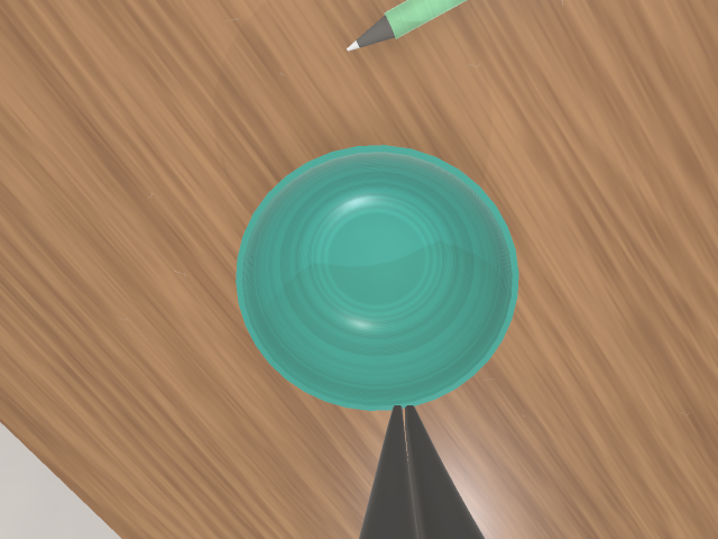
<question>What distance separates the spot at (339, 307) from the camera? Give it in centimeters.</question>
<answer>30.8 centimeters</answer>
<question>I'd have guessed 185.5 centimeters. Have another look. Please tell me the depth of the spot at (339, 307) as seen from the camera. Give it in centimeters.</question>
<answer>30.8 centimeters</answer>
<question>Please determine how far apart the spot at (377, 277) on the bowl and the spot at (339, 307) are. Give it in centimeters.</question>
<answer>2.8 centimeters</answer>
